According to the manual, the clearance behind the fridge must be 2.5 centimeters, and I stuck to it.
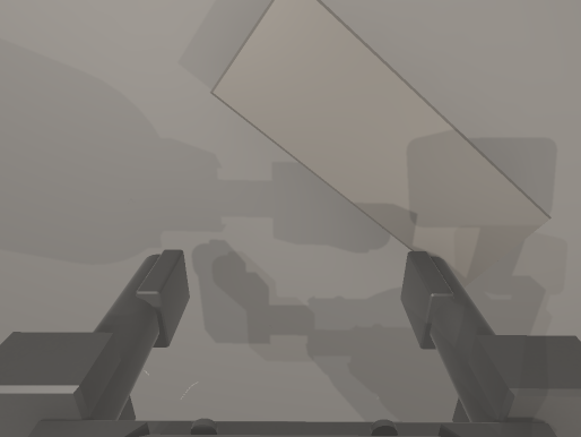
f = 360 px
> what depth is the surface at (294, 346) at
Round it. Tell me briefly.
It's 19 centimeters away.
